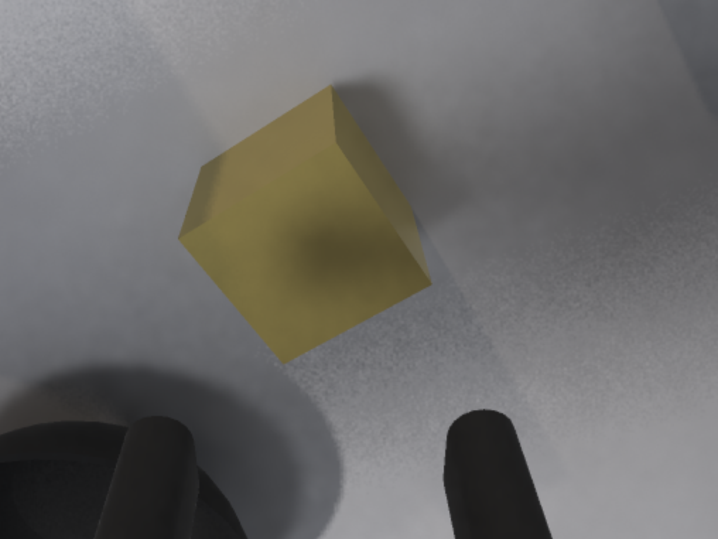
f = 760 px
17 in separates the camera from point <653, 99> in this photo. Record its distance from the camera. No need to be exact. Using the given value, 17 in.
